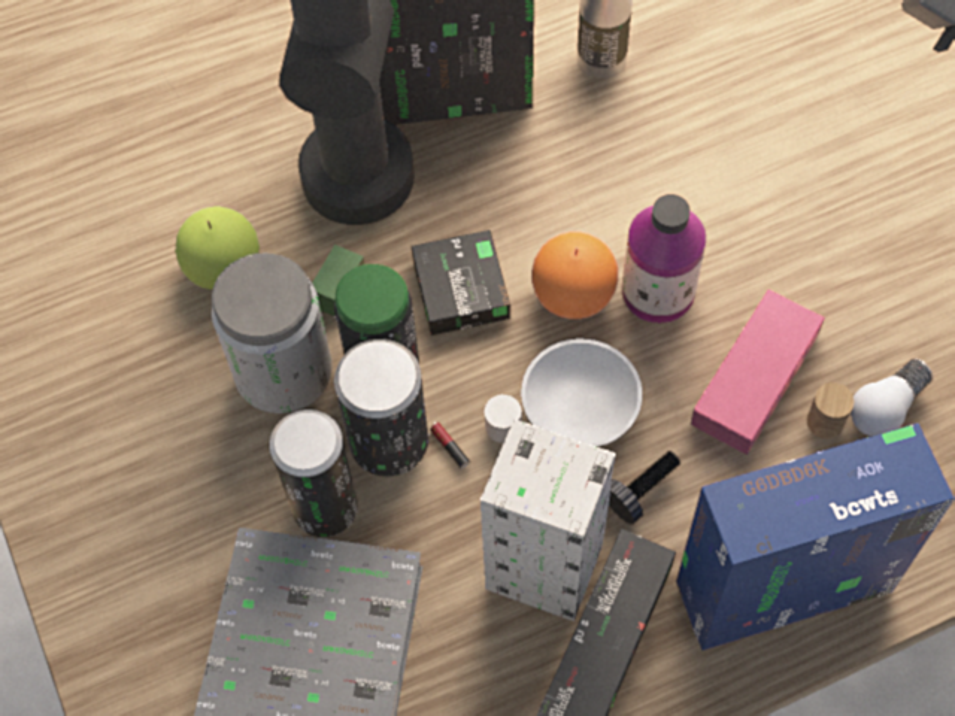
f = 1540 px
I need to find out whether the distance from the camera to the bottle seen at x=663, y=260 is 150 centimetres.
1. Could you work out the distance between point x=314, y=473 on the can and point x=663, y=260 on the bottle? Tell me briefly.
I get 33.4 centimetres.
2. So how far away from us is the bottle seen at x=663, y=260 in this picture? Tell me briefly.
The depth is 123.4 centimetres.
